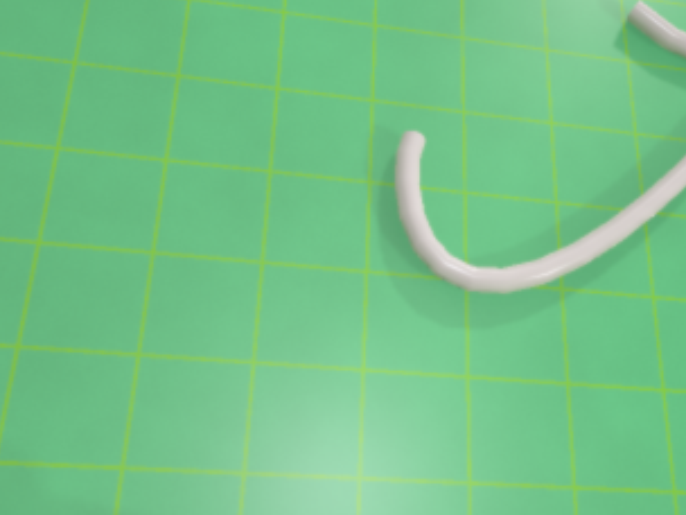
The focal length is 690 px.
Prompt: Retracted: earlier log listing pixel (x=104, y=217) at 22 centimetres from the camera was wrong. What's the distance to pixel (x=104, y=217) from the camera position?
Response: 18.8 centimetres.

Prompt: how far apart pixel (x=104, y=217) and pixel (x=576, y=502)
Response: 14.2 centimetres.

